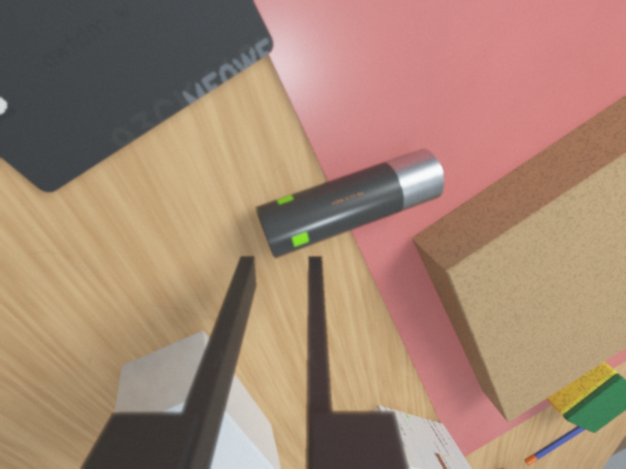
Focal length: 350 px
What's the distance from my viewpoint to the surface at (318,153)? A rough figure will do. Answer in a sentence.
The camera is 13 cm from the surface at (318,153).

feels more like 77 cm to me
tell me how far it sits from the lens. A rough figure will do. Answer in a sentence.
It's about 13 cm away.

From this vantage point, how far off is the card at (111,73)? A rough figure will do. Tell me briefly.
Roughly 10 cm.

